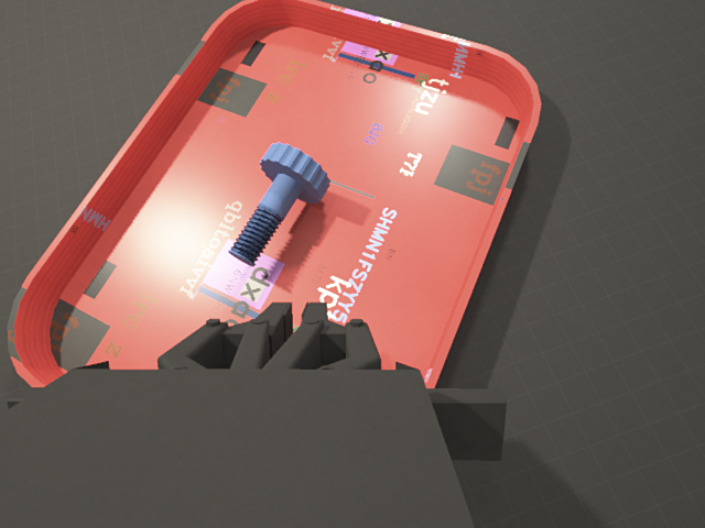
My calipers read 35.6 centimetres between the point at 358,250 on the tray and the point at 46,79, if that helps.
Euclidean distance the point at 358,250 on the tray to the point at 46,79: 35.6 centimetres
